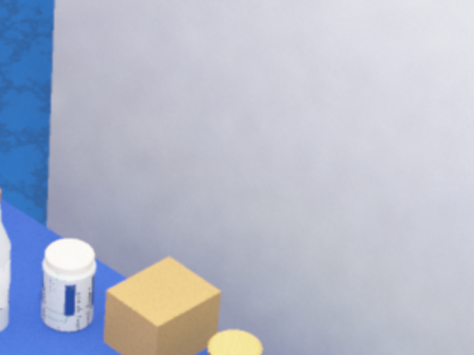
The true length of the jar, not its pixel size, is 0.13 m.
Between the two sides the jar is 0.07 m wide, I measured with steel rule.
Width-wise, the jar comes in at 0.07 m.
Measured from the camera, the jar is 3.63 m away.
